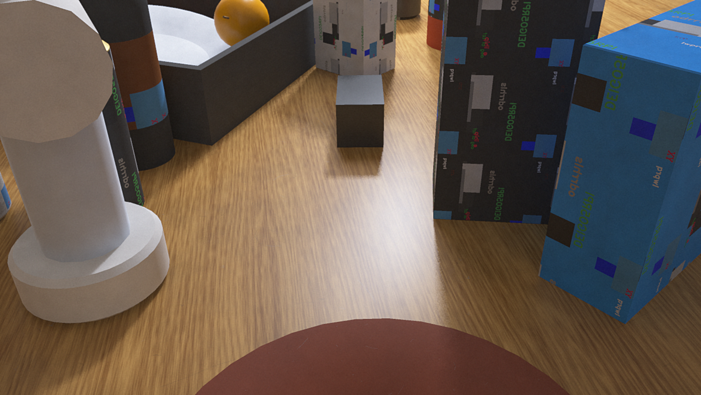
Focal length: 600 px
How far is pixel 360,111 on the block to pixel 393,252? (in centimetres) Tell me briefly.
It comes to 16.9 centimetres.
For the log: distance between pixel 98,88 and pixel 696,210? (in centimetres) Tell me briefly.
~35.3 centimetres
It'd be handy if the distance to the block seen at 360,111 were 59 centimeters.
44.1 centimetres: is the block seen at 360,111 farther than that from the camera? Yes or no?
Yes
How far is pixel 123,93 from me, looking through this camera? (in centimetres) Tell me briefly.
Around 49.4 centimetres.
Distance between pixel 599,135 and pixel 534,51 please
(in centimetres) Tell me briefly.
approx 8.3 centimetres
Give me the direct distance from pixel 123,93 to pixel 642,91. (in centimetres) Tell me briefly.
They're about 38.6 centimetres apart.
